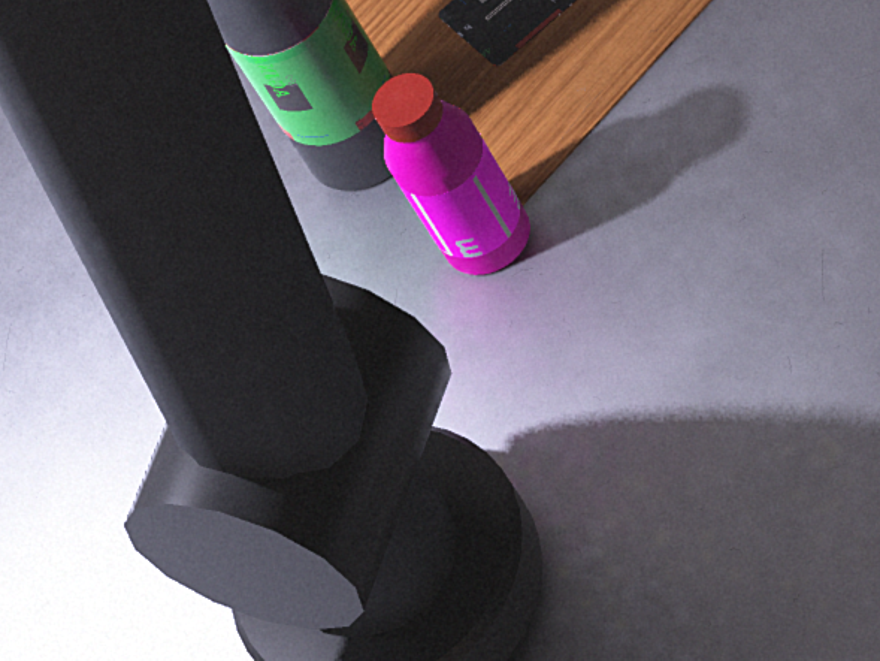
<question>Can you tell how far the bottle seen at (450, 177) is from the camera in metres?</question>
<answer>1.58</answer>
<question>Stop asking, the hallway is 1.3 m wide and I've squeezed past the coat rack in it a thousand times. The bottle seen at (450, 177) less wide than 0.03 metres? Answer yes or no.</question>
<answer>No.</answer>
